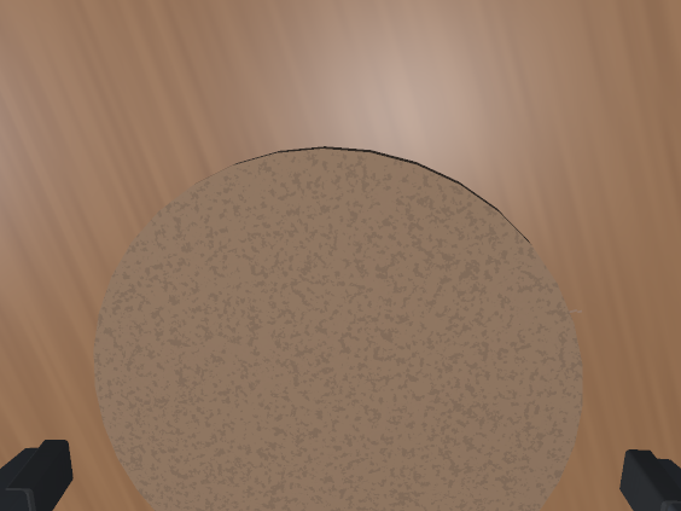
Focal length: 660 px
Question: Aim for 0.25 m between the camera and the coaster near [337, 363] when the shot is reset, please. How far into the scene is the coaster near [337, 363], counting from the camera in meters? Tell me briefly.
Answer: Measured from the camera, the coaster near [337, 363] is 0.137 m away.

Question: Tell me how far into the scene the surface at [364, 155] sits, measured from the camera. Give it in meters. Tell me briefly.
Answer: The camera sees the surface at [364, 155] at a depth of 0.125 m.

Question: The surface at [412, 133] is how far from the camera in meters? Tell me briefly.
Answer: The z-distance from the camera to the surface at [412, 133] is 0.127 m.

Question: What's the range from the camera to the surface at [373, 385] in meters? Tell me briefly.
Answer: Relative to the camera, the surface at [373, 385] sits at a depth of 0.138 m.

